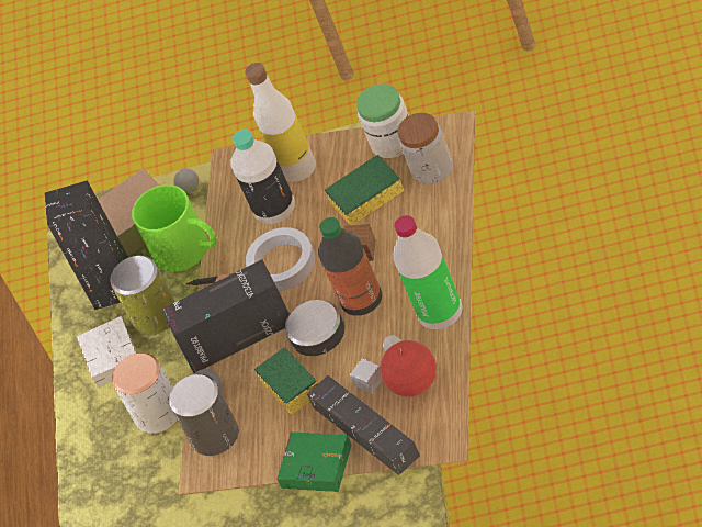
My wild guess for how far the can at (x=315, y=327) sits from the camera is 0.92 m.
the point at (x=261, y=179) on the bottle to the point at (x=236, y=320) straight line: 0.24 m
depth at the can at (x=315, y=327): 4.13 m
